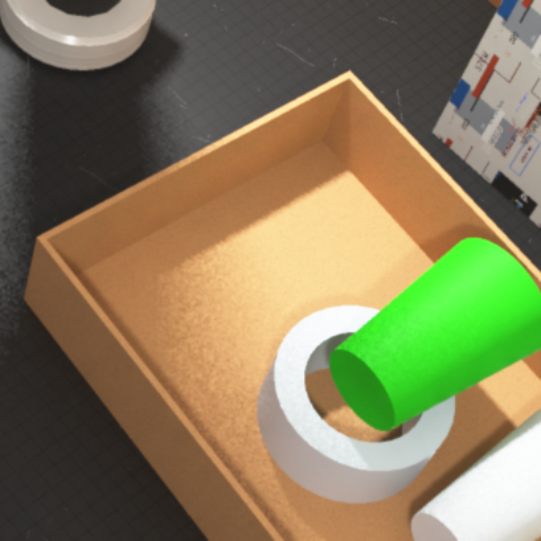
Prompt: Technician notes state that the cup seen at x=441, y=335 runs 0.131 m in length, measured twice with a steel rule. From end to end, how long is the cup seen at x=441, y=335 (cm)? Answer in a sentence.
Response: The answer is 13.1 cm.

